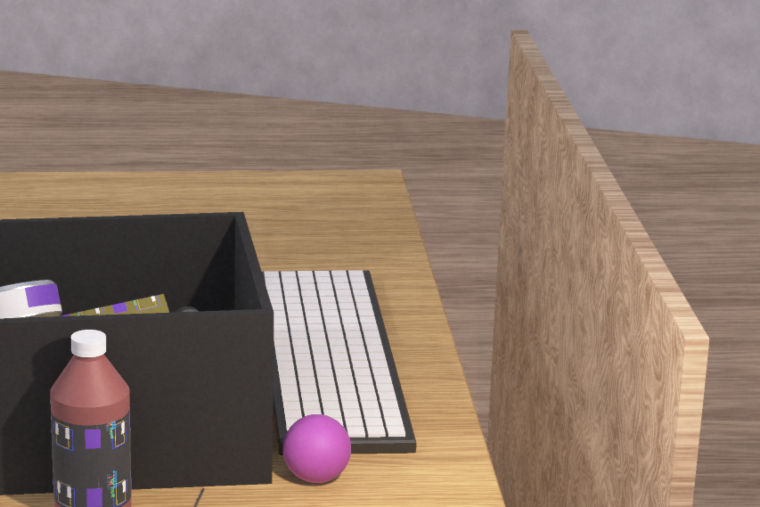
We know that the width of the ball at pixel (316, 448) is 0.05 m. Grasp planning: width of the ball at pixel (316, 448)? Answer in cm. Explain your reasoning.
Real span ~ 5.0 cm, as given
Answer: 5.0 cm
